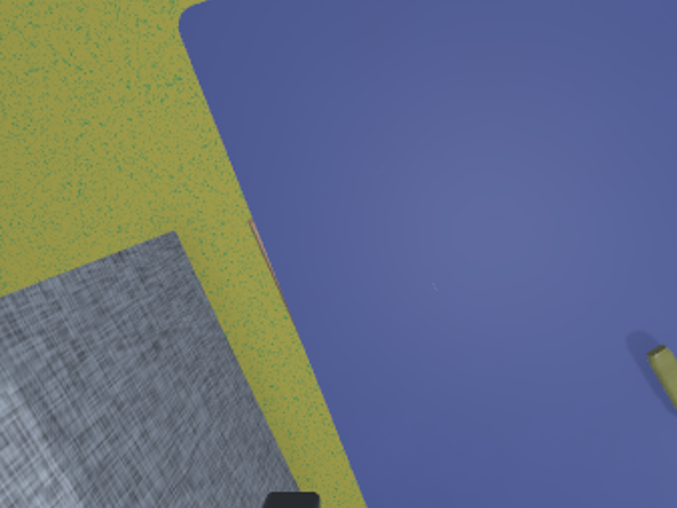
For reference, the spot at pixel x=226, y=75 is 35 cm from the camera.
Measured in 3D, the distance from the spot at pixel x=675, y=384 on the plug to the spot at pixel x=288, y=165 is 25 cm.
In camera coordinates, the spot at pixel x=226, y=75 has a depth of 35 cm.
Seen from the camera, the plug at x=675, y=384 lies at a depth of 34 cm.
